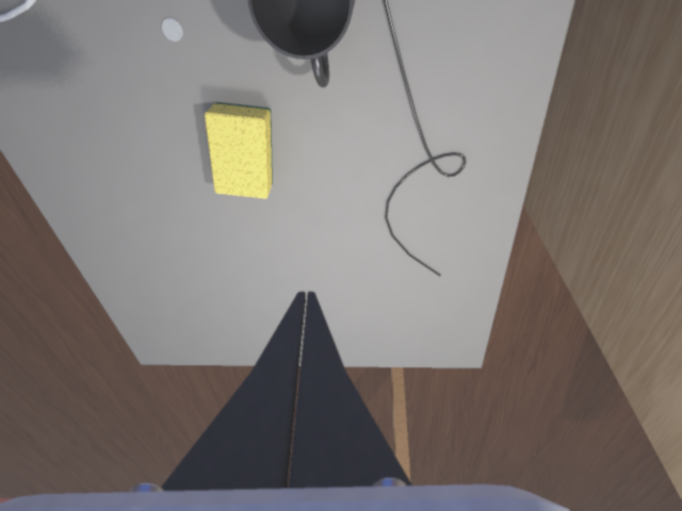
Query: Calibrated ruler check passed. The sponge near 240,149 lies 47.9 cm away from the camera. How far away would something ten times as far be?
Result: That would be 479 cm.
